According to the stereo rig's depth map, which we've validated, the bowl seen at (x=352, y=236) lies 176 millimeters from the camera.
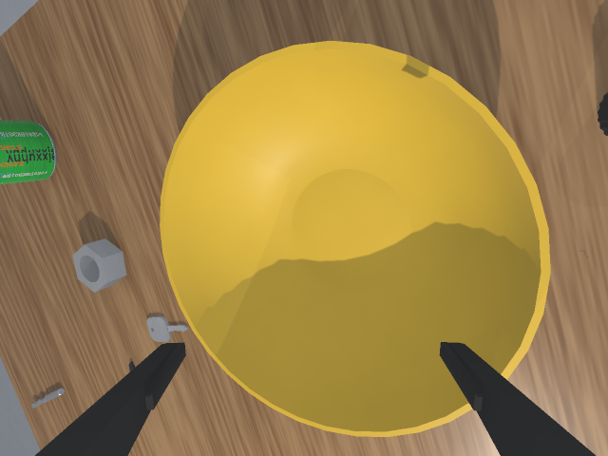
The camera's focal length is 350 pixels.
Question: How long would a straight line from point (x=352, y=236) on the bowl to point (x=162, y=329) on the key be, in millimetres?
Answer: It comes to 160 millimeters.

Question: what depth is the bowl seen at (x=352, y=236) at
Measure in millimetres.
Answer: The depth is 176 millimeters.

